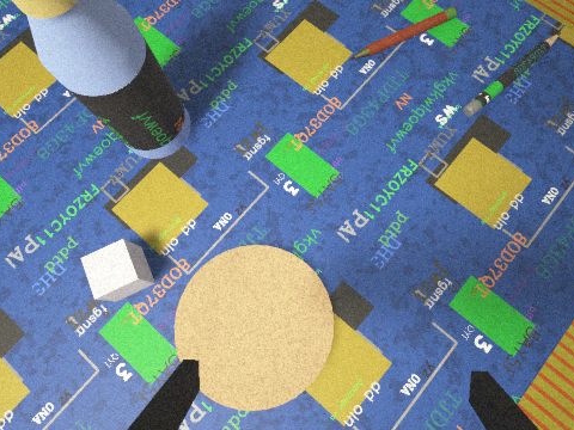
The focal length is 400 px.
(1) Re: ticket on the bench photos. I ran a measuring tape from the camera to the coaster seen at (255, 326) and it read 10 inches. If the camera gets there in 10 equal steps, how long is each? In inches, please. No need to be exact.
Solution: 1 inch
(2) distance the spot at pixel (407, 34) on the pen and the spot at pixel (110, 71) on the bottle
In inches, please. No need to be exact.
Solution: 8 inches
